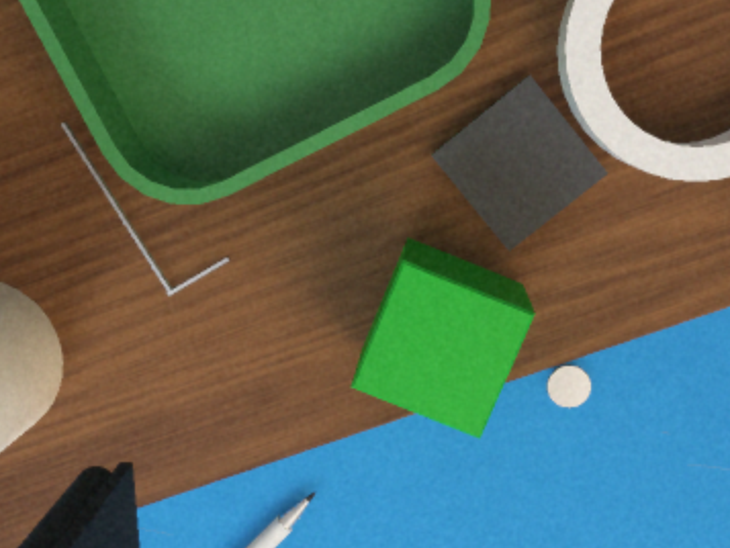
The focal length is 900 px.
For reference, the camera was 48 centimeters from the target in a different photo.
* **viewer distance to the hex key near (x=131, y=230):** 39 centimeters
